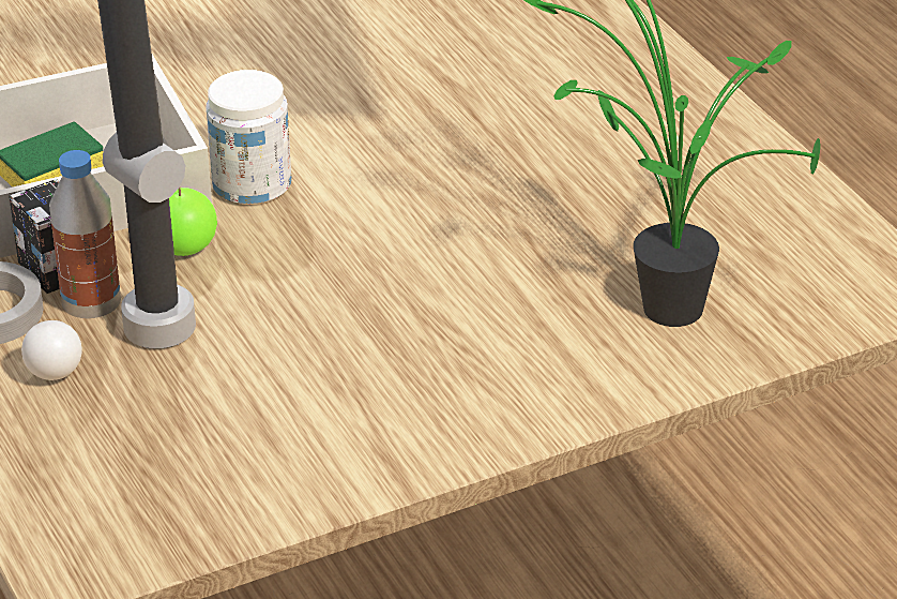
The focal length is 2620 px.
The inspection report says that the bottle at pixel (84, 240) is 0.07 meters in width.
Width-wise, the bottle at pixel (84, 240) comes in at 0.07 meters.
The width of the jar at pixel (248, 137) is 0.1 meters.
